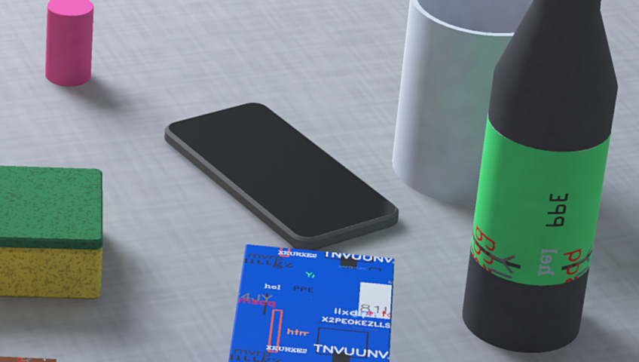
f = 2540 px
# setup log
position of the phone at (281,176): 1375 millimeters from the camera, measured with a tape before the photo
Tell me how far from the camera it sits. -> 1375 millimeters
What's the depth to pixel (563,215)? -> 1221 millimeters
